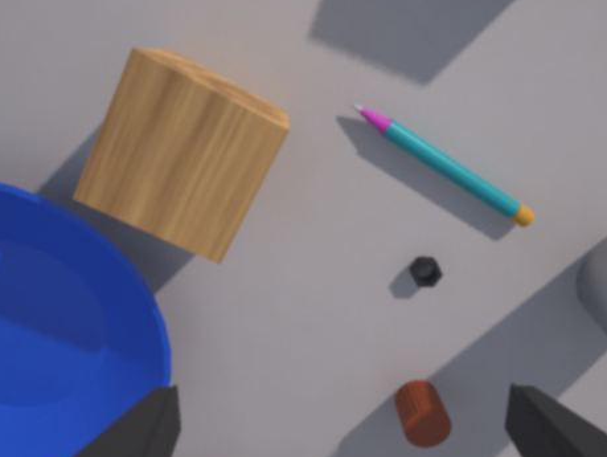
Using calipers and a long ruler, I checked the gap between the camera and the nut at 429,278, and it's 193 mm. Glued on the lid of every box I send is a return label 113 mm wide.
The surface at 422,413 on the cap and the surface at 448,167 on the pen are 101 mm apart.
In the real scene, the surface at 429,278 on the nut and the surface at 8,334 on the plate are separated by 171 mm, point to point.
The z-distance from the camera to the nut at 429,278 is 193 mm.
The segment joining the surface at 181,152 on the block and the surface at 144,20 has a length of 60 mm.
